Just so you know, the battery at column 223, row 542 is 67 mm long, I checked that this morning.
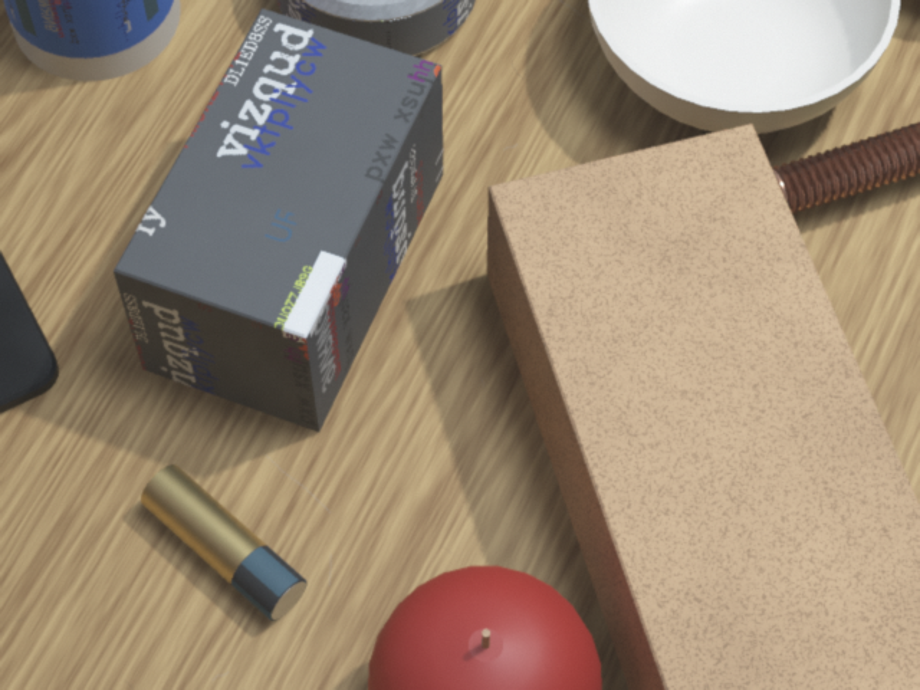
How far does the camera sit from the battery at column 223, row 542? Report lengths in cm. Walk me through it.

Actual size: about 6.7 cm (from the question)
Edge pixels: (152, 479), (294, 605)
Apparent size = sqrt((294 - 152)^2 + (605 - 479)^2) = 190 px
Focal length: about 1930 px
Depth = focal length * actual size / apparent size = 1930 * 6.7 / 190 = 68.1 cm
